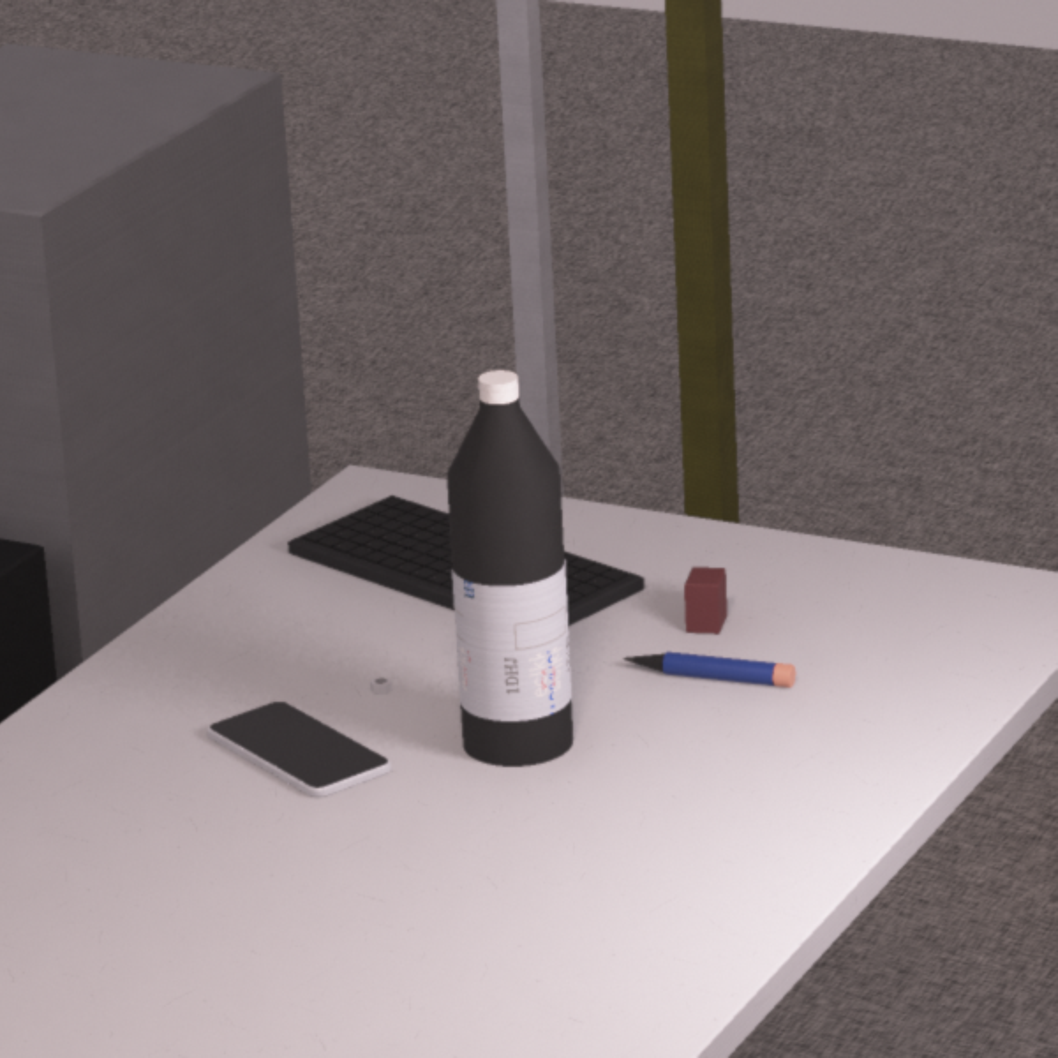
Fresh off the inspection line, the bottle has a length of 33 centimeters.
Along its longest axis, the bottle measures 33 centimeters.
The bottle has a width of 9 centimeters.
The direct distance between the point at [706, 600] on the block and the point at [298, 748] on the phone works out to 40 centimeters.
